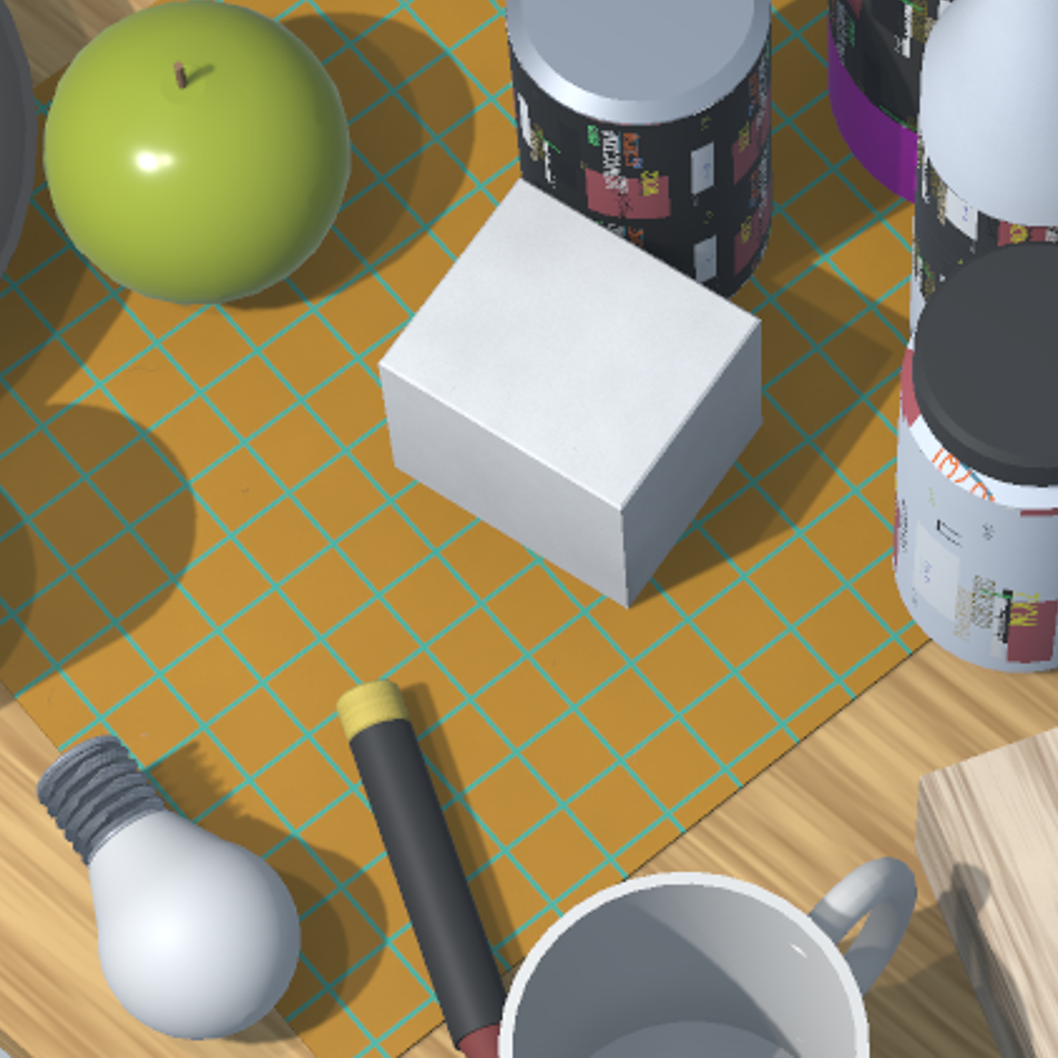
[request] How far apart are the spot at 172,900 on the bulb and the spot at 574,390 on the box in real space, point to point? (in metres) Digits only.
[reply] 0.16
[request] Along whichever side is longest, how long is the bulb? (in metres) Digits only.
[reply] 0.08
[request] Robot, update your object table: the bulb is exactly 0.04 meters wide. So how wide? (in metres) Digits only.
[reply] 0.04
